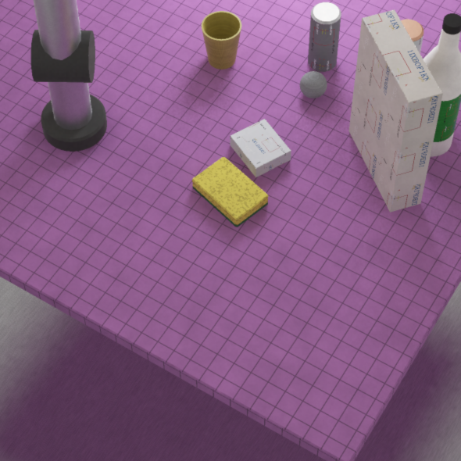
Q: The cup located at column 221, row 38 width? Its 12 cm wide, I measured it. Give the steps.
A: Physical span ≈ 12.0 cm (from the question)
Answer: 12.0 cm
